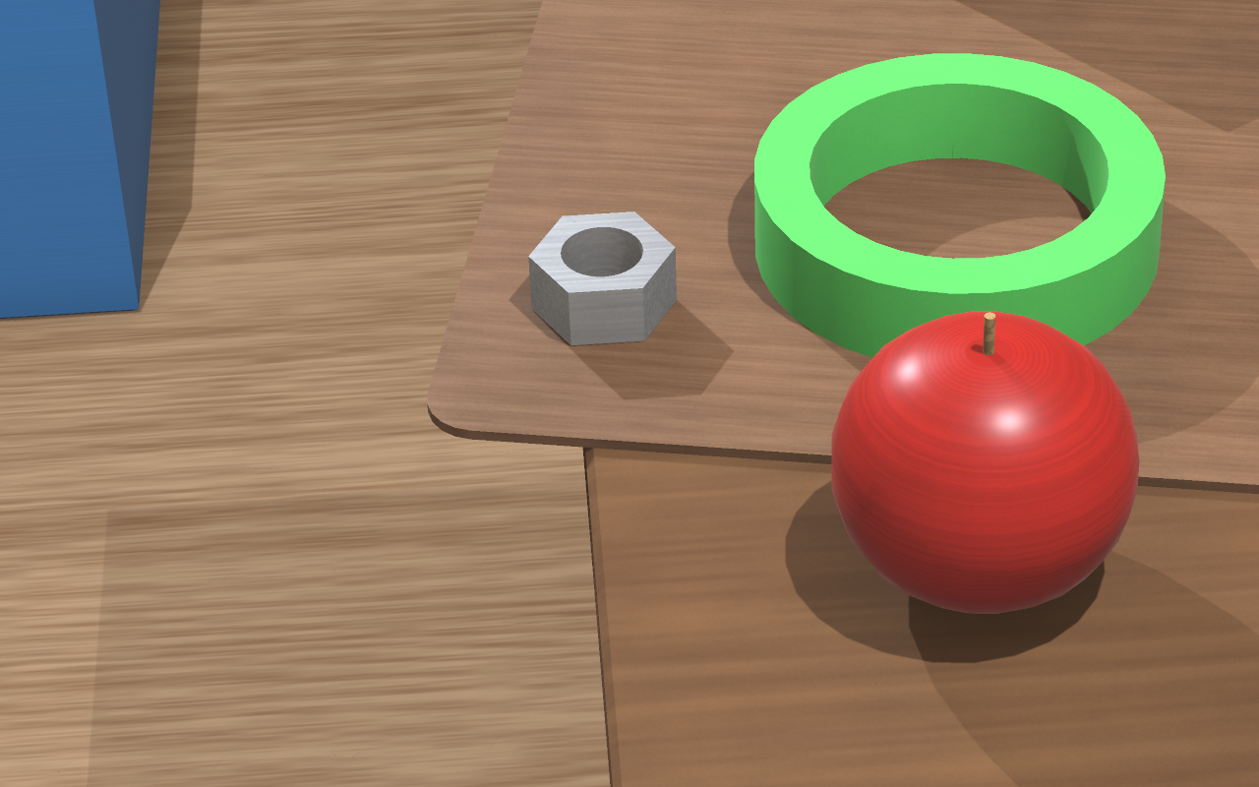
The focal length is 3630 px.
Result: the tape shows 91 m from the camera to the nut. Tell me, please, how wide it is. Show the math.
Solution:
91 m can't be right, so I'll go by the picture.
Distance ≈ 91.3 cm
Edges: (531, 283), (675, 274)
Span in pixels = √((675 − 531)² + (283 − 274)²) = 144 px
Real span = distance × span in pixels / focal length = 91.3 × 144 / 3630 = 3.6 cm
